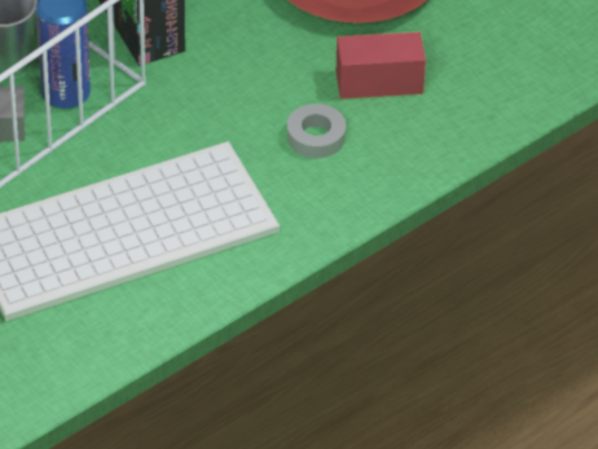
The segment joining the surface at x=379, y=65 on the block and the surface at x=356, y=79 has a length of 0.03m.
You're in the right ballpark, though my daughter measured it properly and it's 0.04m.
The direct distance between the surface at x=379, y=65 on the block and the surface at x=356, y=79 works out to 0.04m.
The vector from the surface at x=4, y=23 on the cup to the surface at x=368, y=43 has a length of 0.51m.
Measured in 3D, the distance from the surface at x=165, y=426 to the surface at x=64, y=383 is 1m.
